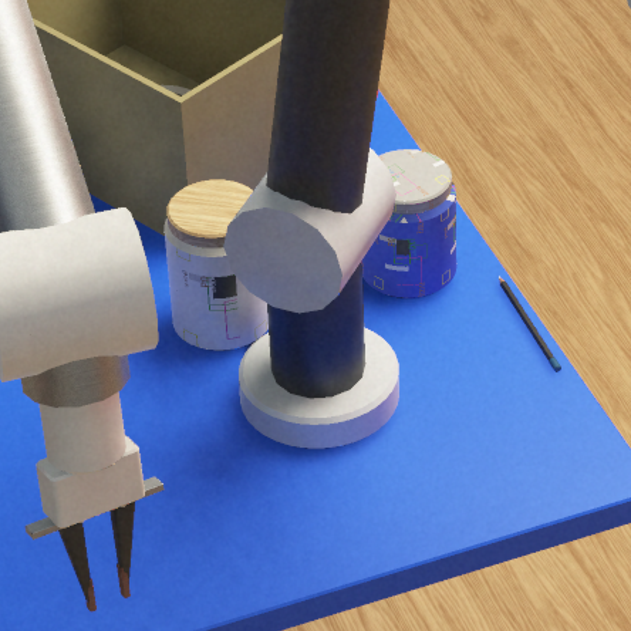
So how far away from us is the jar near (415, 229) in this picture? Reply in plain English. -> The depth is 247cm.
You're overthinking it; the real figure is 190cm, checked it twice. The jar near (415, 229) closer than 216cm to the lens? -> yes
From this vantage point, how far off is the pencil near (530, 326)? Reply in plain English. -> Depth: 191cm.
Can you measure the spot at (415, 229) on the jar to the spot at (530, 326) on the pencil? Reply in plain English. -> I get 10cm.
